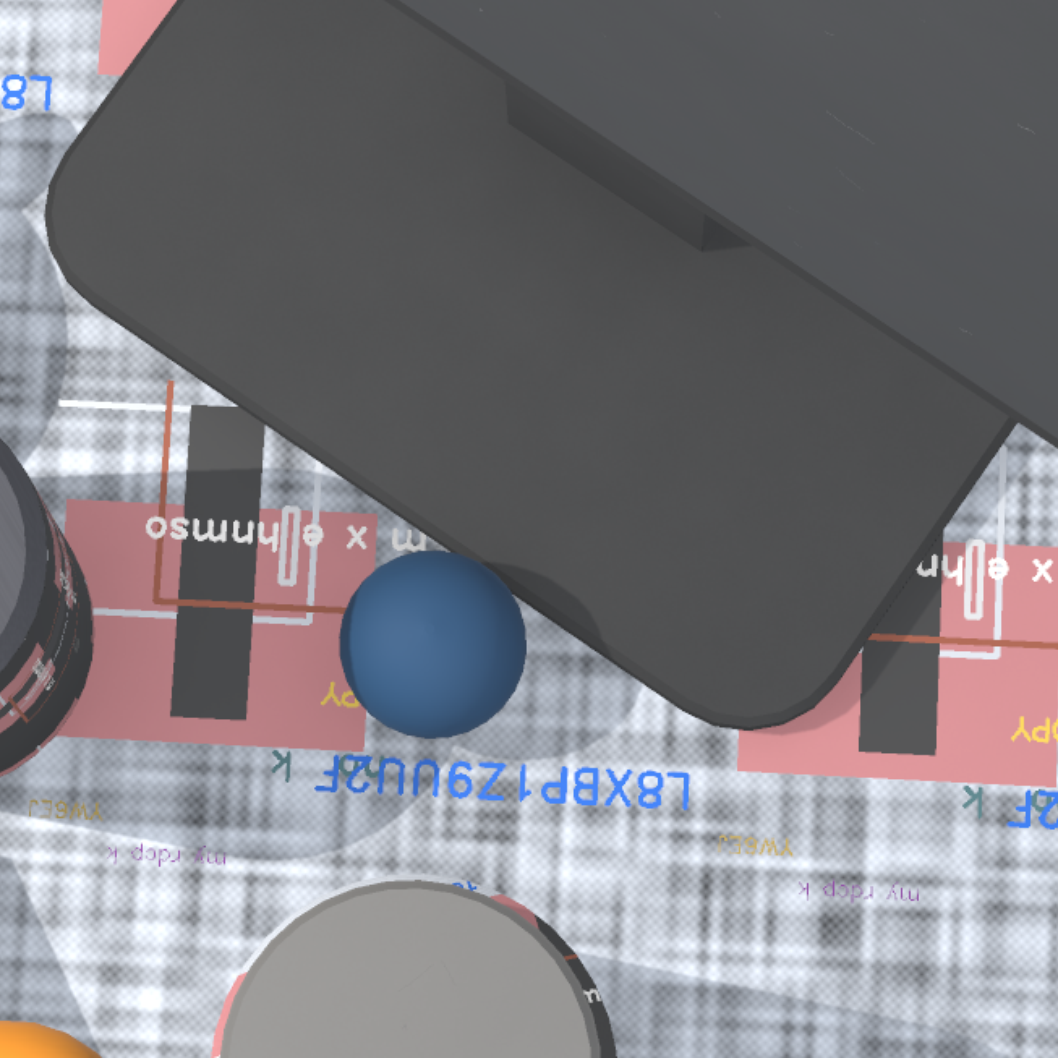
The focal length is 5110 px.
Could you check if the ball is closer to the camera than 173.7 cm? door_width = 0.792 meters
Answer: Yes
